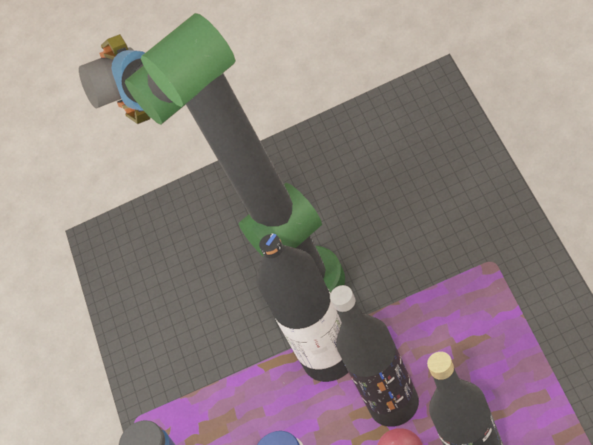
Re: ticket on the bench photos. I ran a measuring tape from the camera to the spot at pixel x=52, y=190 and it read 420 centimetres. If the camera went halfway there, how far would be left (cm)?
210

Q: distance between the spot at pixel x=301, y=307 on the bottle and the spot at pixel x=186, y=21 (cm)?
48

